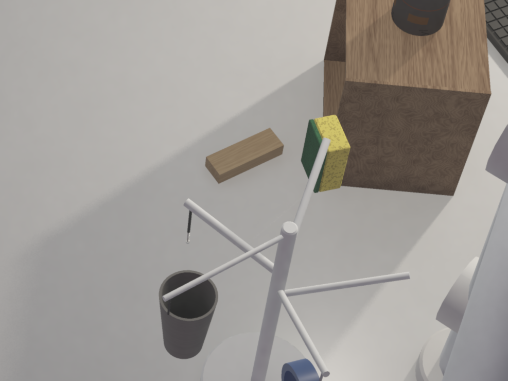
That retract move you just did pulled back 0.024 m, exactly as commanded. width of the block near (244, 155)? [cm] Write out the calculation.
Depth ≈ 208.2 cm
Endpoints: (238, 142), (250, 168)
Span in pixels = √((250 − 238)² + (168 − 142)²) = 29 px
Focal length ≈ 1370 px
True span = depth × span in pixels / focal length = 208.2 × 29 / 1370 = 4.4 cm
